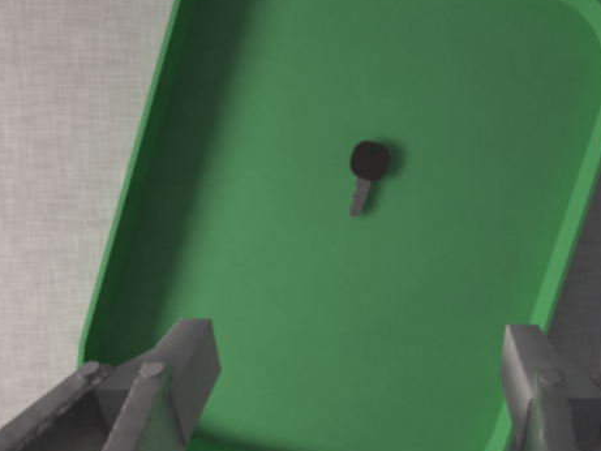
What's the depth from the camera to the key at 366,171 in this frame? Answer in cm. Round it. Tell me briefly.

Roughly 25 cm from the viewpoint.

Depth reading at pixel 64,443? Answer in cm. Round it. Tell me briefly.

That's 12 cm.

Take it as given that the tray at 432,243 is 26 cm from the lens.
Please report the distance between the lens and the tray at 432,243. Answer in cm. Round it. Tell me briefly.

Using the given value, 26 cm.

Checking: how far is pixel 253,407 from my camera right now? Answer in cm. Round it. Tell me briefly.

28 cm.

